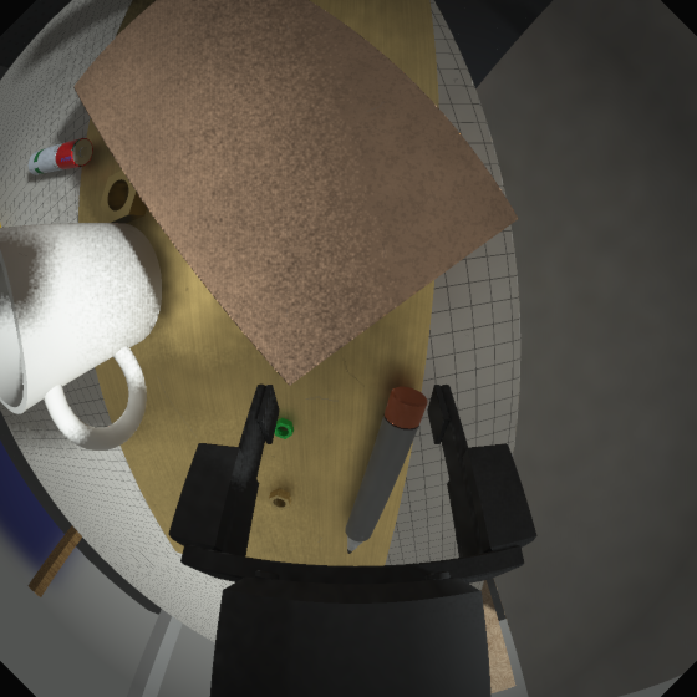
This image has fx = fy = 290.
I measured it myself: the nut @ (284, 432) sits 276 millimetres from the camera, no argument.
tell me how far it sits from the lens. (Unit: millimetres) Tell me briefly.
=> 276 millimetres, going by the figure you gave.
